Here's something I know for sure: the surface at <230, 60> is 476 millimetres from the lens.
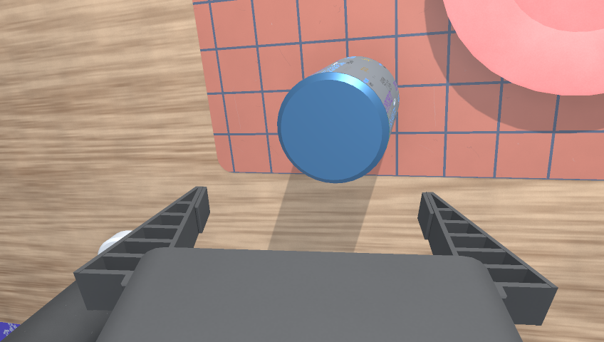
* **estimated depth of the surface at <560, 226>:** 439 millimetres
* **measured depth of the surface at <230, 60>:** 476 millimetres
